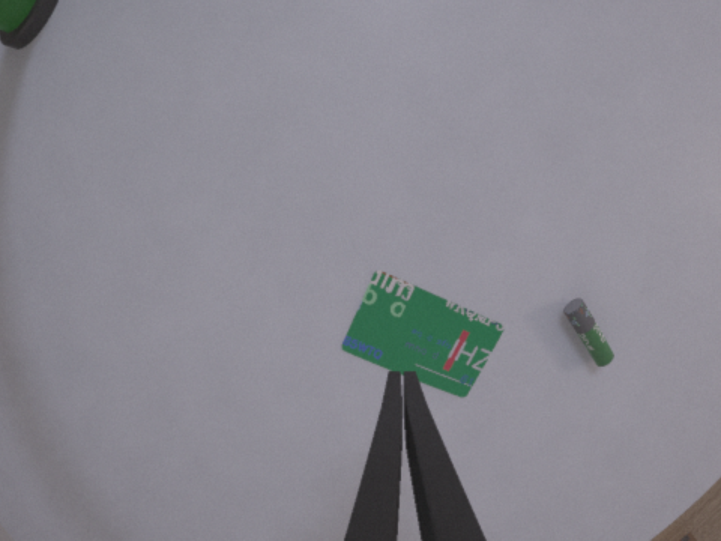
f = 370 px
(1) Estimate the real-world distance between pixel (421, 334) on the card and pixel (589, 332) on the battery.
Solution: About 0.105 m
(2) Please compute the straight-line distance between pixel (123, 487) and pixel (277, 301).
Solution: About 0.274 m
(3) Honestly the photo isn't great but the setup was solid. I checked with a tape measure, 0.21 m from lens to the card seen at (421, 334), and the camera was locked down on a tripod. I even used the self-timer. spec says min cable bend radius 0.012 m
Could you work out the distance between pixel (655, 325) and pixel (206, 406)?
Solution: About 0.327 m
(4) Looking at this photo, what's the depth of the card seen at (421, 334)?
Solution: 0.21 m
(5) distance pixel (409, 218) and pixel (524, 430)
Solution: About 0.165 m
